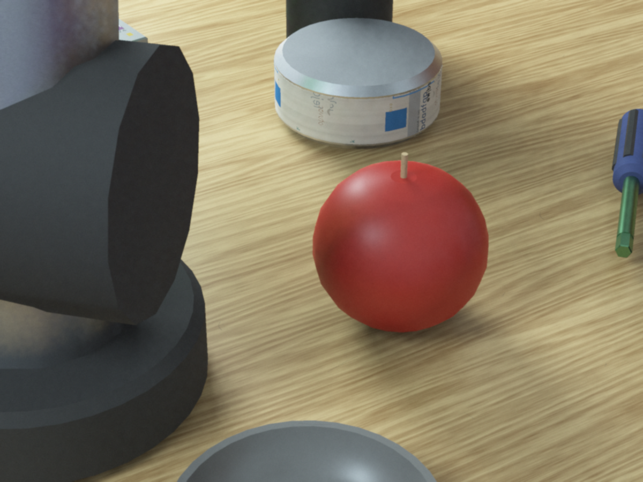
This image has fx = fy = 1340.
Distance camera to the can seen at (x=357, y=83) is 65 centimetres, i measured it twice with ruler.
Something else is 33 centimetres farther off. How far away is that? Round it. It works out to 98 centimetres.
